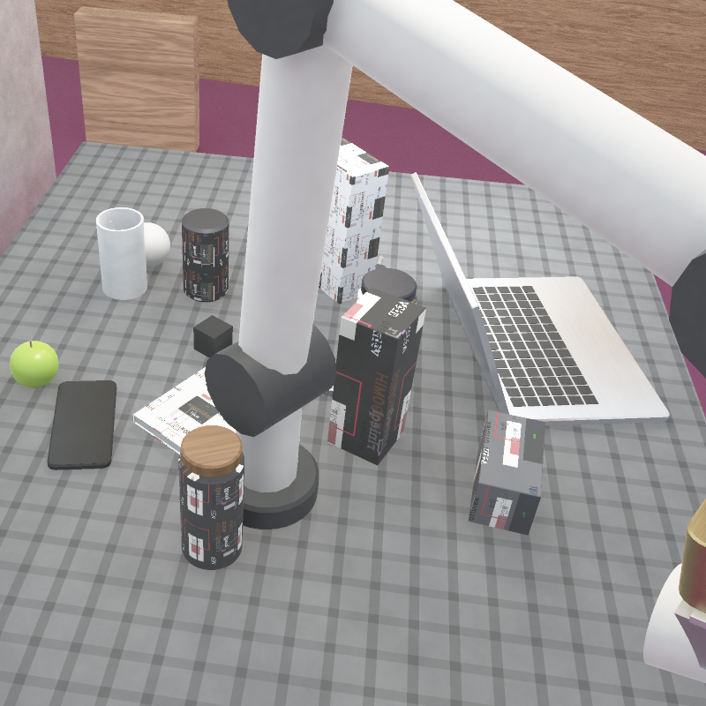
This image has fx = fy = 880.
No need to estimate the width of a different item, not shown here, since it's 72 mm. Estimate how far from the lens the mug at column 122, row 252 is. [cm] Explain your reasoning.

True size: about 6.2 cm
Edges: (100, 255), (145, 252)
Size in pixels = sqrt((145 - 100)^2 + (255 - 252)^2) = 45 px
Depth = focal length * true size / size in pixels = 880 * 6.2 / 45 = 121.2 cm
